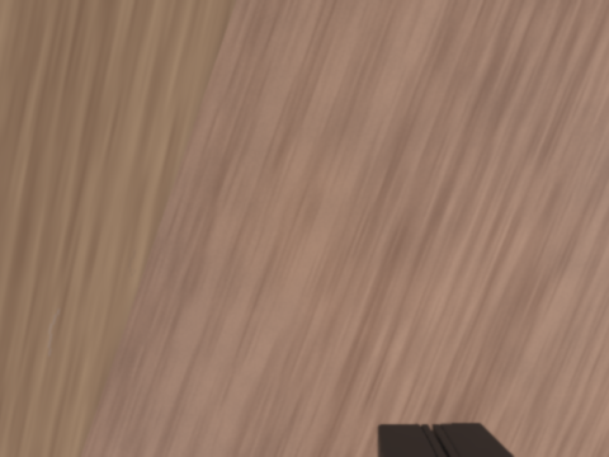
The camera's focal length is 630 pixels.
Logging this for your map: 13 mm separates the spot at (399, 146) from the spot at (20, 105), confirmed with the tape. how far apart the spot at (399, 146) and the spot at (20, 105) 13 mm can't be right. It looks like about 13 centimeters.
